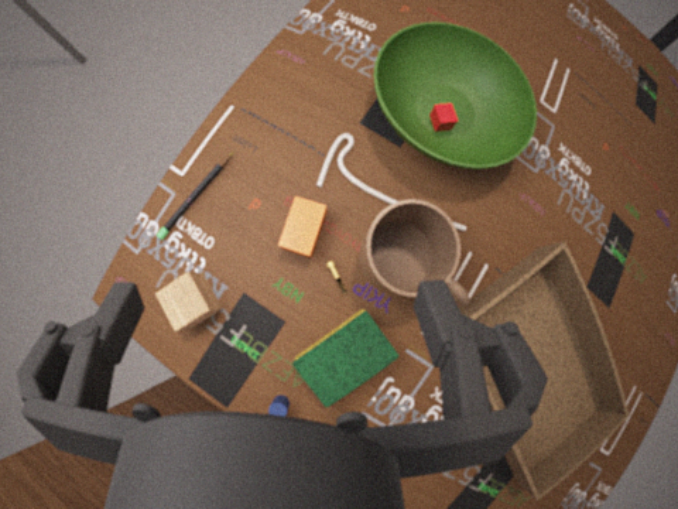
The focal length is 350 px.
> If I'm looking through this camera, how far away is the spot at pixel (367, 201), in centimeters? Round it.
37 centimeters
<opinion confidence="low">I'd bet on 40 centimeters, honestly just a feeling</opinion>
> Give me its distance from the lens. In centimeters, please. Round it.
37 centimeters
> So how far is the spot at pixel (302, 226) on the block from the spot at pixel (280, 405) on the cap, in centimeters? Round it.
18 centimeters
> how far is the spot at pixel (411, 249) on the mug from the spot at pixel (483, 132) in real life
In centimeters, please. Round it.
17 centimeters
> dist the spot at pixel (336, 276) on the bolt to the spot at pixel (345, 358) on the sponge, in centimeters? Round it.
8 centimeters
